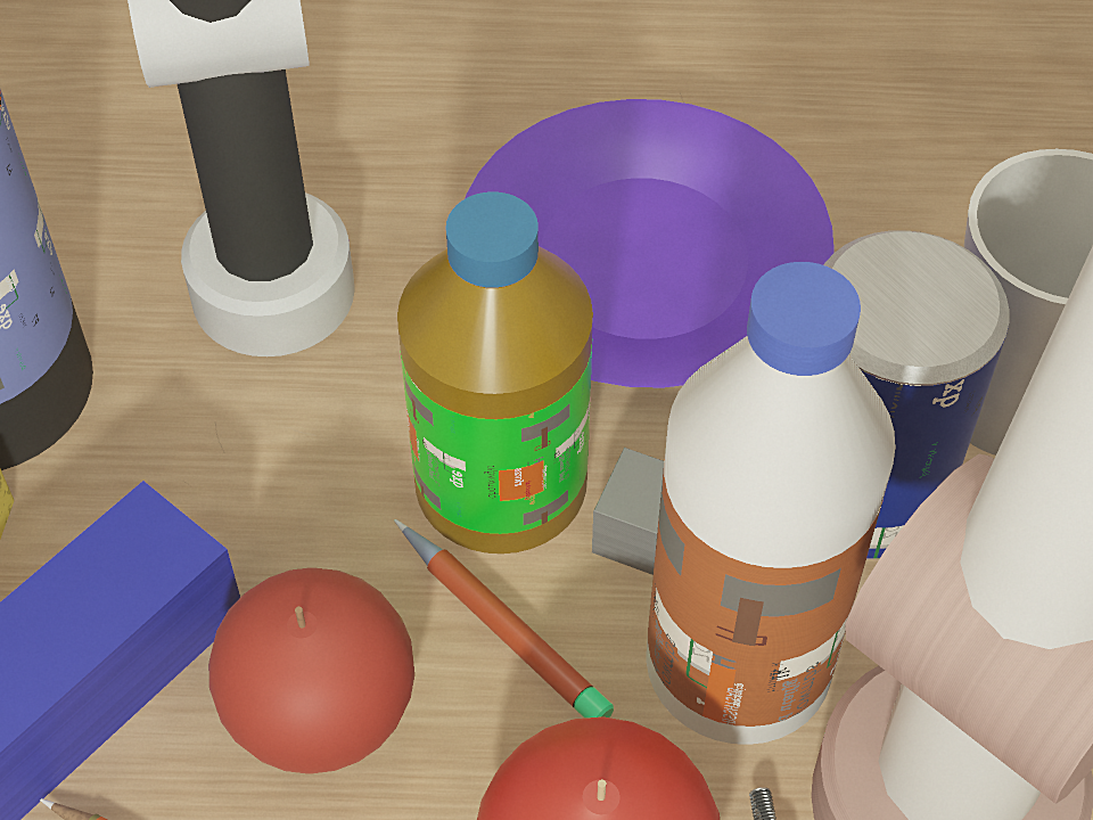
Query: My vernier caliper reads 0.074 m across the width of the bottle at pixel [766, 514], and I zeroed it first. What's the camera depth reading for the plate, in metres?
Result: The camera is separated from the plate by 0.878 m.
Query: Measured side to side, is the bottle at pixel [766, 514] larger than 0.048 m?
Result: yep
